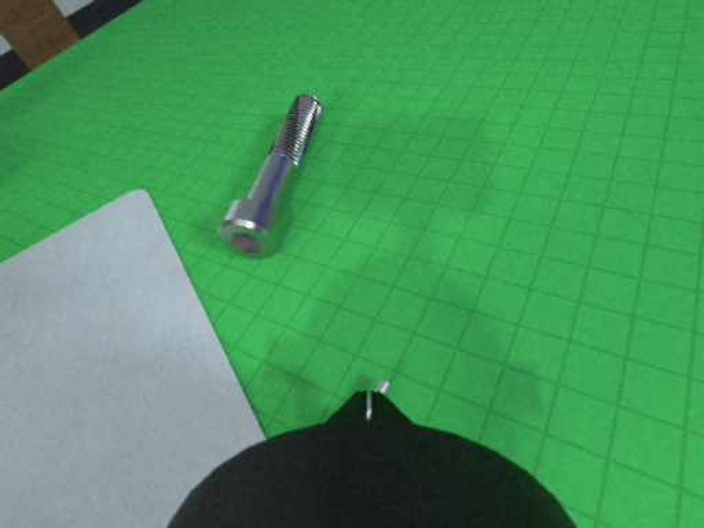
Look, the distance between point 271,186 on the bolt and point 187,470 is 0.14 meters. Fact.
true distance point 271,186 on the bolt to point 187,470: 0.14 meters
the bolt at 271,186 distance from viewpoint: 0.221 meters
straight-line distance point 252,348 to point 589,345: 0.141 meters
